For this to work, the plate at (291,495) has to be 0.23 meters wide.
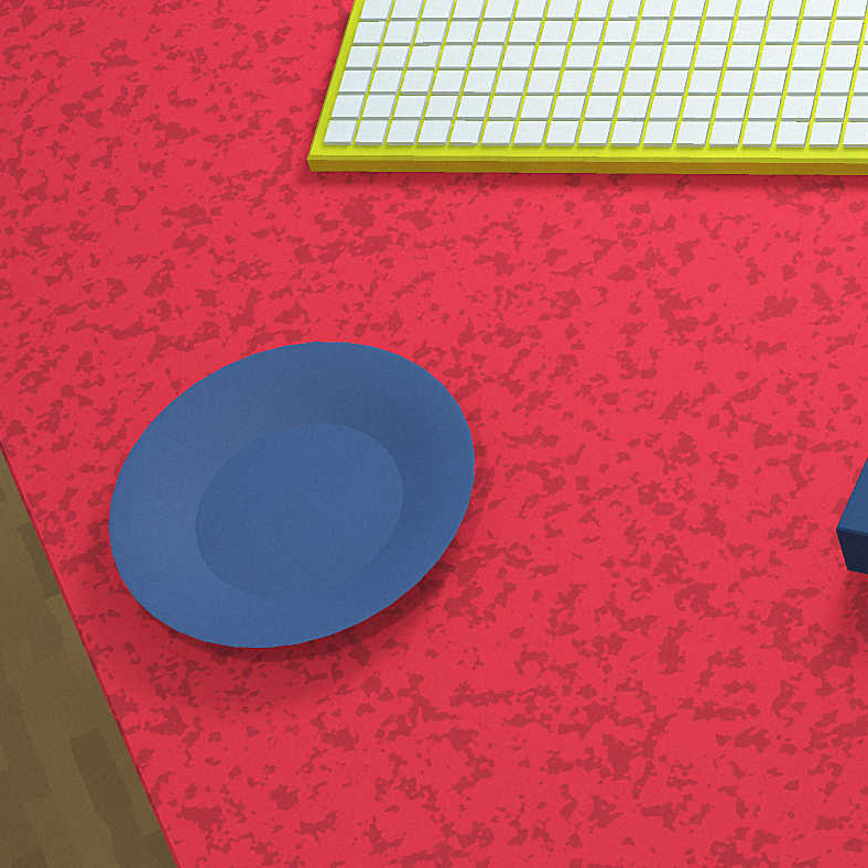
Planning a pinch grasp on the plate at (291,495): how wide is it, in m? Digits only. 0.2
